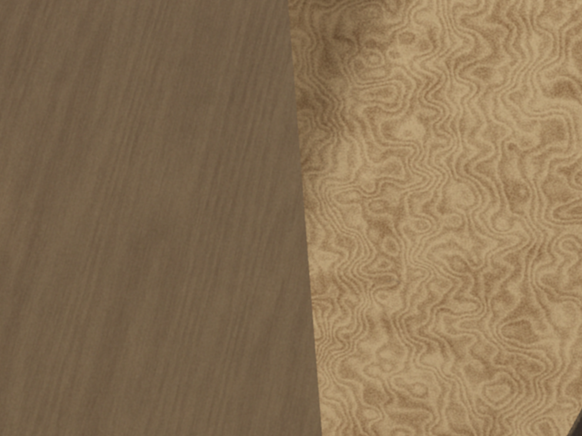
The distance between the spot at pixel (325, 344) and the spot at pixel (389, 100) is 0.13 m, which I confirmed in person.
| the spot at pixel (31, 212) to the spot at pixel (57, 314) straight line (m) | 0.146 |
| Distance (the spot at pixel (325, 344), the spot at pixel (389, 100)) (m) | 0.13 |
